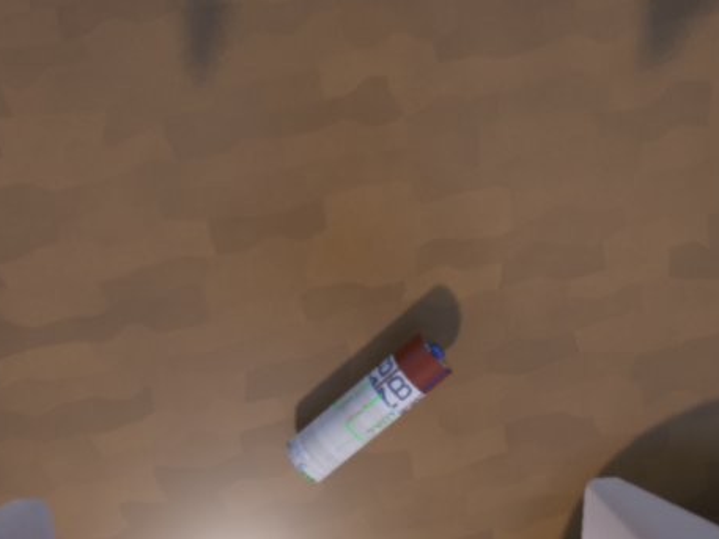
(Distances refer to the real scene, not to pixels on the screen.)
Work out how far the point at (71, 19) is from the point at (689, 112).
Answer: 16 cm.
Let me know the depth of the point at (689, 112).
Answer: 18.5 cm.
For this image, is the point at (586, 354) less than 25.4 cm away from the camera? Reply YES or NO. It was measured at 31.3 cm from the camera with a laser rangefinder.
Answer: NO.
